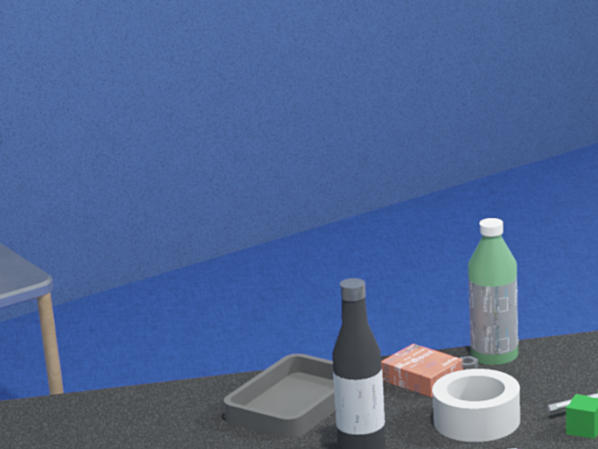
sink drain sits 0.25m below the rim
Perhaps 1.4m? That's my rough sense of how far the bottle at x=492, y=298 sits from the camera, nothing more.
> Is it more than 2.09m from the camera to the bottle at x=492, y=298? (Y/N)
Y
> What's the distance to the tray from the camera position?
2.66m
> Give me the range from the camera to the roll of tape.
2.53m
